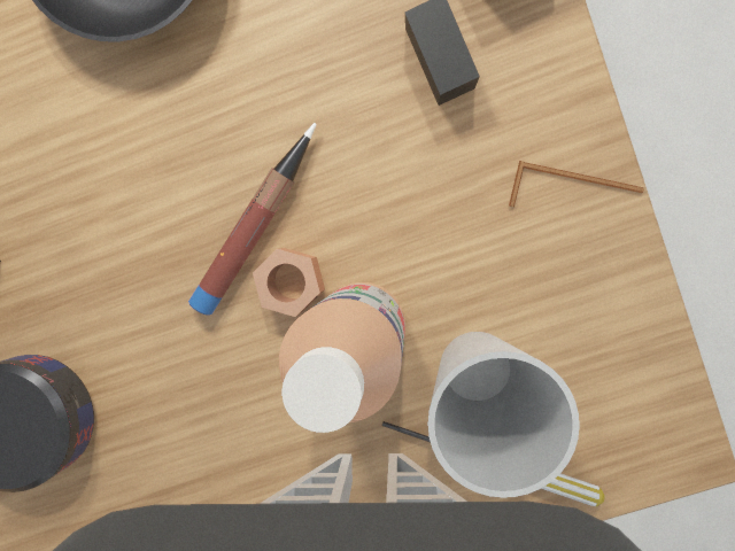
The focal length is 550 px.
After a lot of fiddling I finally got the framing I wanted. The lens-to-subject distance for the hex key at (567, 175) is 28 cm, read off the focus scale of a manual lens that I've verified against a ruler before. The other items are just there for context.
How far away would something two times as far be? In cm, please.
56

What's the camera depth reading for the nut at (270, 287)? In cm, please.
28.9

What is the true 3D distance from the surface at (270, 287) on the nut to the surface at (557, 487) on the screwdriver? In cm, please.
18.2

